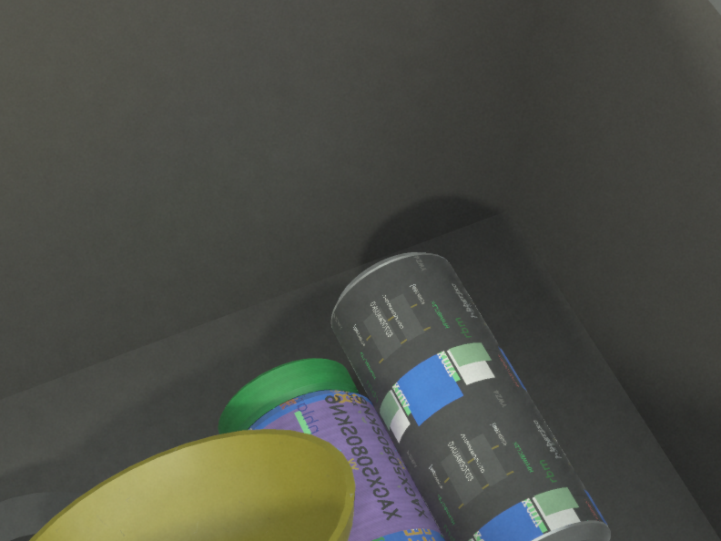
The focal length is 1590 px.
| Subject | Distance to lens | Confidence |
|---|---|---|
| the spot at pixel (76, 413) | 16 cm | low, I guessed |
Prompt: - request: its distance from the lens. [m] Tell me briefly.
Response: About 0.649 m from the camera.

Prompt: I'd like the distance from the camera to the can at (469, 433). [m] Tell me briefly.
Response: It's roughly 0.563 m from the lens.

